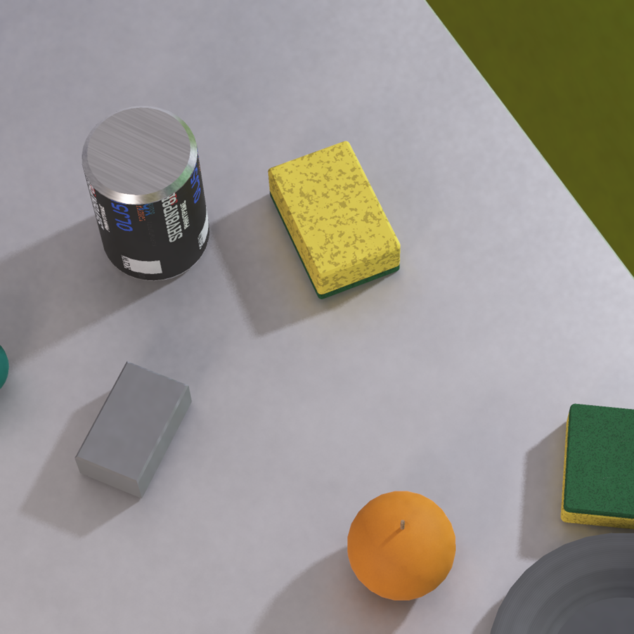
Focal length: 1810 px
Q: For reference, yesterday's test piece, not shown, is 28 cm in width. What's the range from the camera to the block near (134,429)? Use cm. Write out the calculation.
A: Actual size ≈ 4.9 cm
Edge pixels: (100, 411), (168, 446)
Size in the image = sqrt((168 - 100)^2 + (446 - 411)^2) = 76 px
Distance from the camera = focal length * actual size / size in the image = 1810 * 4.9 / 76 = 116.7 cm
